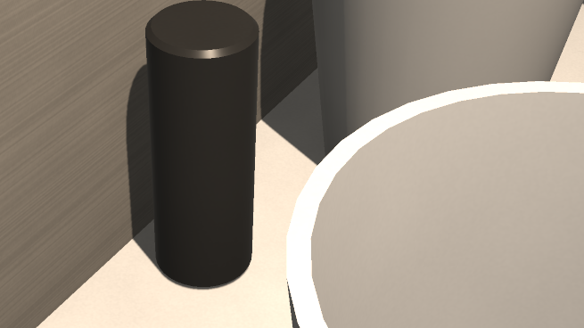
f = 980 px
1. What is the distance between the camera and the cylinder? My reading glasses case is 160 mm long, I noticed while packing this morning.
222 mm
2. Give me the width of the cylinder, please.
25 mm
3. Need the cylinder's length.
72 mm
